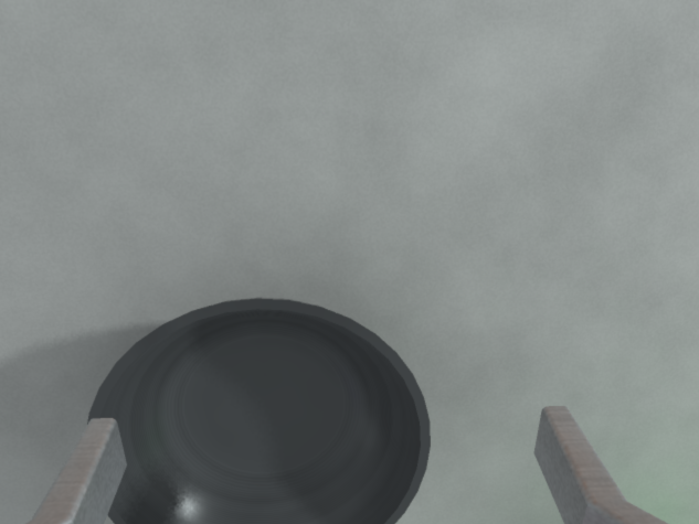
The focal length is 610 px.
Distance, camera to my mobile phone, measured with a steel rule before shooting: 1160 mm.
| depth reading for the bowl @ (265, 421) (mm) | 197 |
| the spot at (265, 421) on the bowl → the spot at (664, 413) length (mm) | 142 |
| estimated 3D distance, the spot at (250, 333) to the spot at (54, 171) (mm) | 71 |
